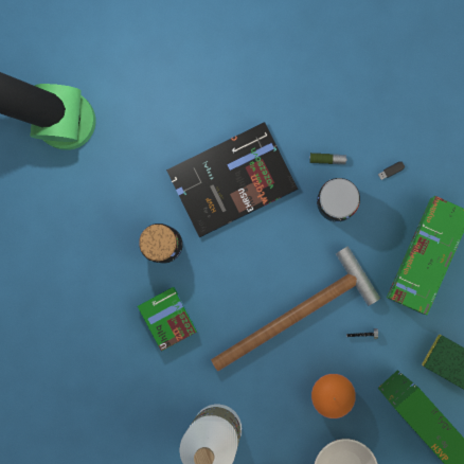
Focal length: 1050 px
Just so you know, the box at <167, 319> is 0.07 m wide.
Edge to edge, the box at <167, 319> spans 0.07 m.
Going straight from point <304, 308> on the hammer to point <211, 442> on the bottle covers 0.34 m.
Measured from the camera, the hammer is 1.84 m away.
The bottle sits 1.59 m from the camera.
